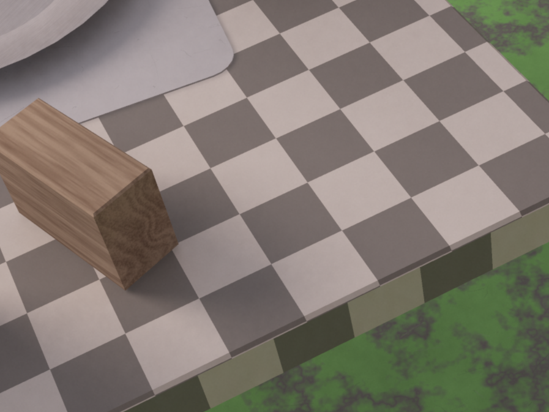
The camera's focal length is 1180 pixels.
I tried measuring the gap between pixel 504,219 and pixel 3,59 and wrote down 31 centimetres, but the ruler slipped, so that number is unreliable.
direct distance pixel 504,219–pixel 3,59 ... 27.5 centimetres.
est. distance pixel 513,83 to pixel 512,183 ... 6.4 centimetres.
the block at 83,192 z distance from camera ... 48.7 centimetres.
